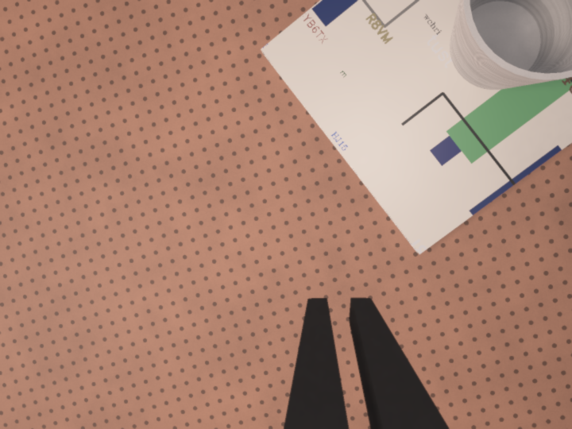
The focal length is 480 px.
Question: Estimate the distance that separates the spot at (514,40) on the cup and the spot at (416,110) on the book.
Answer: 7 cm.

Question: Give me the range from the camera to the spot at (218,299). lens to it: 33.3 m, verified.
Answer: Roughly 33.3 cm. The 33.3 m figure must have the wrong number or unit.

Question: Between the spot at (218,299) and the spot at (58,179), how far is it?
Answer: 14.1 cm.

